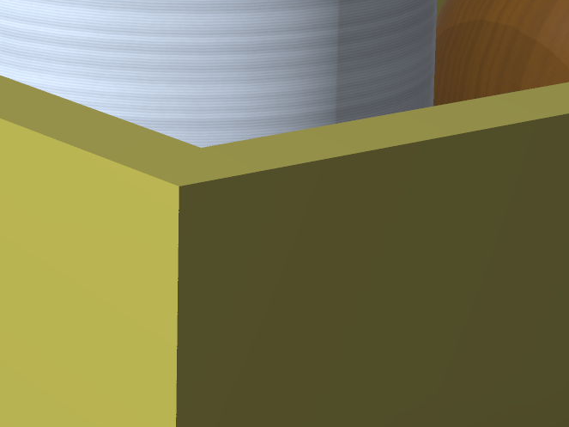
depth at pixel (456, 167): 15.4 inches
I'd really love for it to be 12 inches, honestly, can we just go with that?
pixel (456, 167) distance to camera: 15.4 inches
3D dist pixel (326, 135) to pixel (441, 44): 6.2 inches
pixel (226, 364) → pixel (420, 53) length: 4.2 inches
